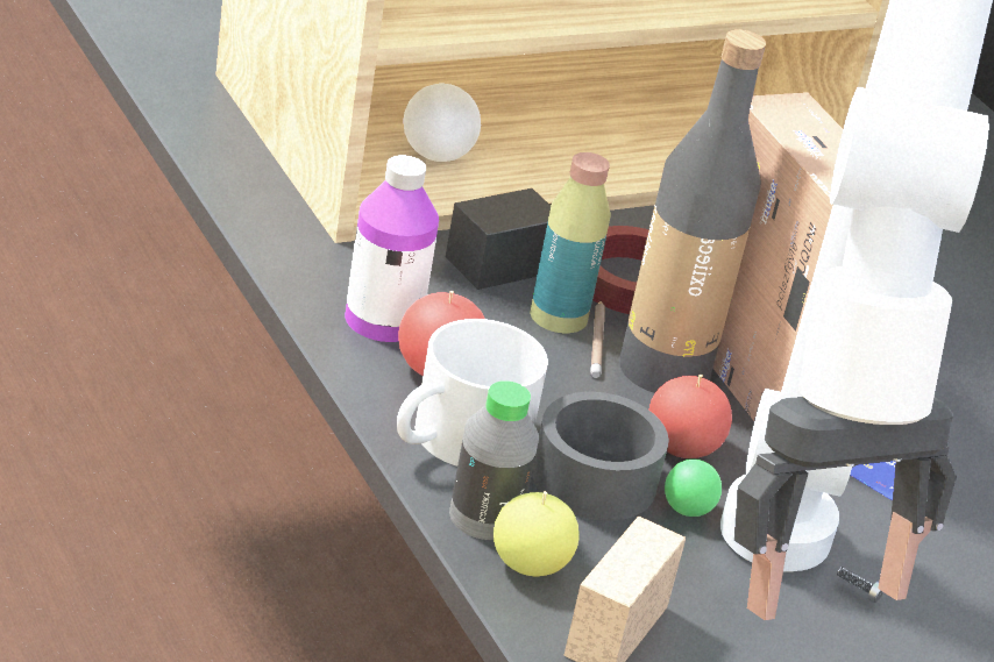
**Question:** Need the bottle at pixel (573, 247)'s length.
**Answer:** 0.16 metres

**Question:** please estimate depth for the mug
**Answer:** 1.72 metres

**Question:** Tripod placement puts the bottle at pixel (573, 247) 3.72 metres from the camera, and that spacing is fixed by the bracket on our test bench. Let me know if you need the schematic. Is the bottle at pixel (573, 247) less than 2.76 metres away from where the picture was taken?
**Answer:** no

